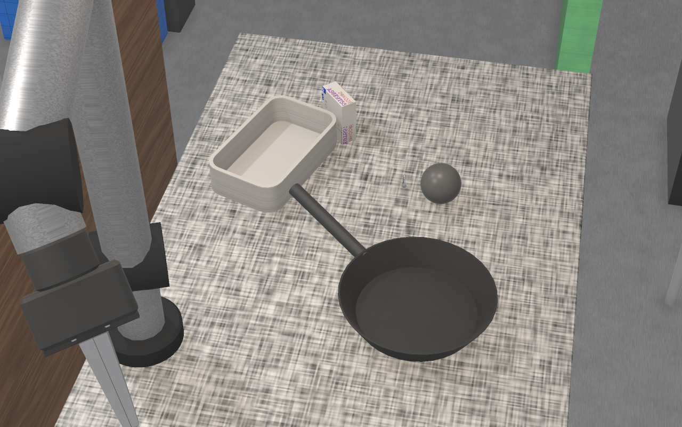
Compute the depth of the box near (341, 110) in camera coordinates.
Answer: 6.4ft
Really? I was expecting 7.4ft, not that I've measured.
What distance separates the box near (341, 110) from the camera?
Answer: 6.4ft
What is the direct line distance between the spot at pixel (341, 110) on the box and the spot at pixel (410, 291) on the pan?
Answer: 1.3ft
